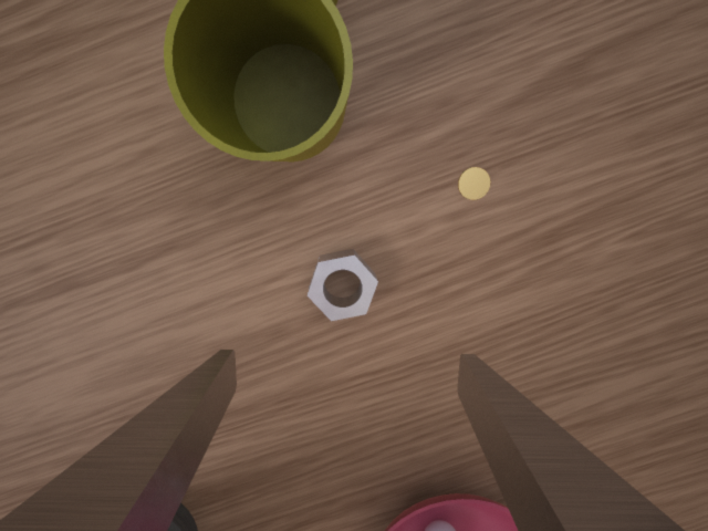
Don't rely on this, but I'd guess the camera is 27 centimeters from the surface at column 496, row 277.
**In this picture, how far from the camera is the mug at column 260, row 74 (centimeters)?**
Its depth is about 24 centimeters.

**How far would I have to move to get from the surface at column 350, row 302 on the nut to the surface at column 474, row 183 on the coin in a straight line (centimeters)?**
Roughly 11 centimeters in a straight line.

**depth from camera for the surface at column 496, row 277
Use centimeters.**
Depth: 28 centimeters.

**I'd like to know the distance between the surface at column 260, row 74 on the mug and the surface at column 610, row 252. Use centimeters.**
Looks like 25 centimeters.

